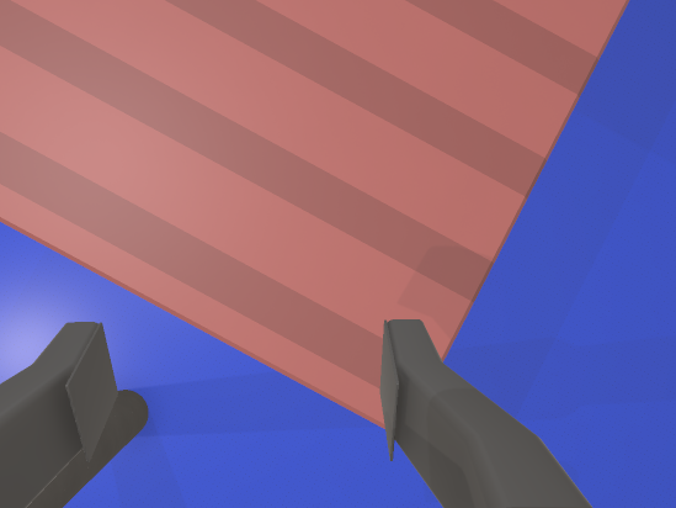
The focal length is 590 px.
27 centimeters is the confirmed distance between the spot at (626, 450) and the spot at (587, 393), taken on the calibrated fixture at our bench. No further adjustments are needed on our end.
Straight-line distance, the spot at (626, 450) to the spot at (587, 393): 27 centimeters.
